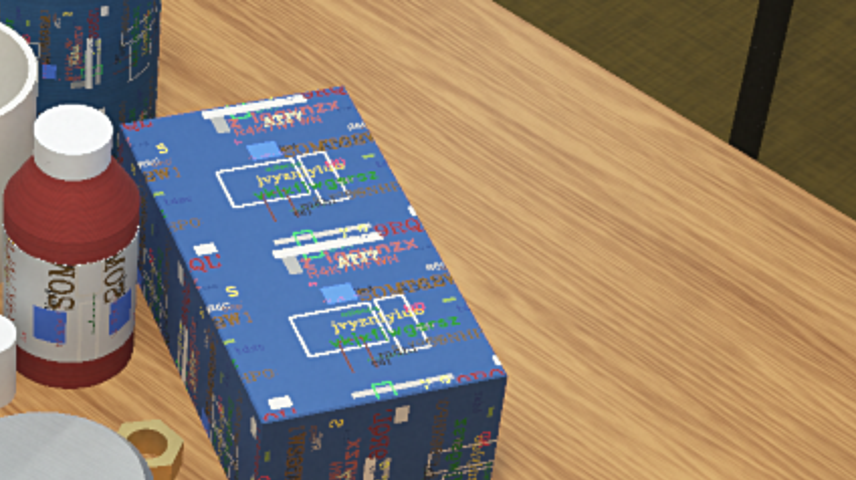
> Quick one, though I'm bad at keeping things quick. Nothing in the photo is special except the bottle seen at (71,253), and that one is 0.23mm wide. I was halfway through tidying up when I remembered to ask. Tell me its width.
It looks closer to 53mm, so I'd double-check that 0.23mm.
